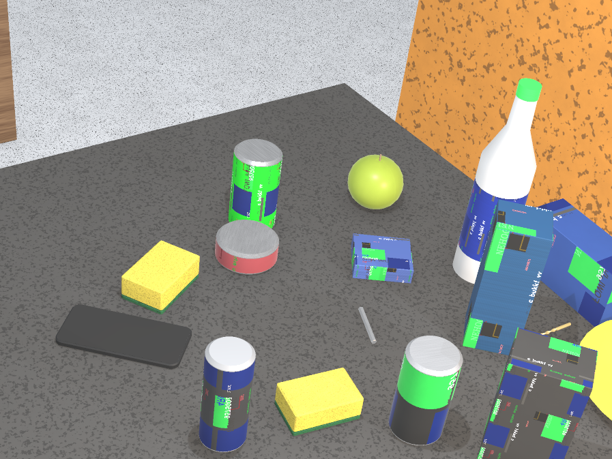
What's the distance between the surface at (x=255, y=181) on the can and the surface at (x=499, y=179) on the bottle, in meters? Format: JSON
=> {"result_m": 0.33}
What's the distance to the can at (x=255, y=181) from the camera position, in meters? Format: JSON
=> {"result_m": 1.42}
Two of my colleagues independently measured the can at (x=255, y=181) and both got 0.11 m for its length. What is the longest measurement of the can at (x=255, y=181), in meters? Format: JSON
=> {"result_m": 0.11}
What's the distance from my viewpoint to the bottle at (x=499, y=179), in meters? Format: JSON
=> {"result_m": 1.35}
